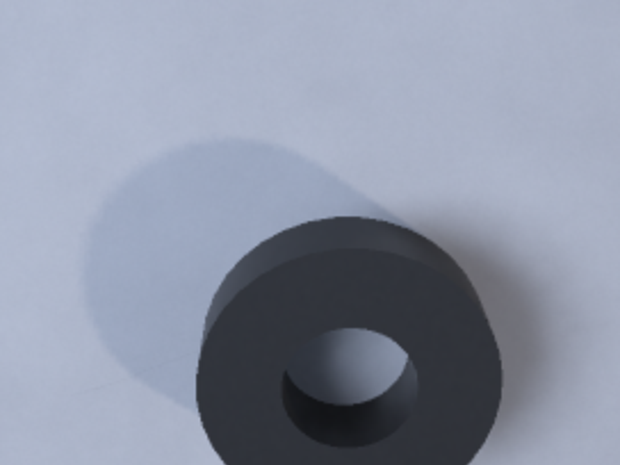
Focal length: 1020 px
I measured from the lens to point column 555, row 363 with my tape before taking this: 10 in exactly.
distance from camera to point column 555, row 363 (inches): 10
